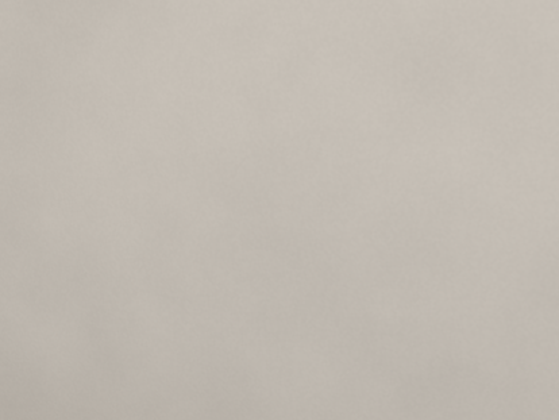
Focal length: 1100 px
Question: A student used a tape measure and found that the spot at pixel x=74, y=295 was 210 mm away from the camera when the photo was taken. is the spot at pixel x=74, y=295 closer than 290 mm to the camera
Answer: Yes

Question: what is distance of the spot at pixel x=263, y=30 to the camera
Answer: Around 177 mm

